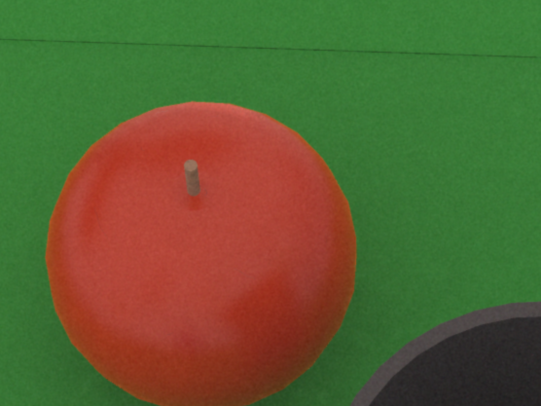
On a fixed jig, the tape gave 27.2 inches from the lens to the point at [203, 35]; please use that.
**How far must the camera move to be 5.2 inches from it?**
22 inches

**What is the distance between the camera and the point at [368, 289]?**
around 26.1 inches

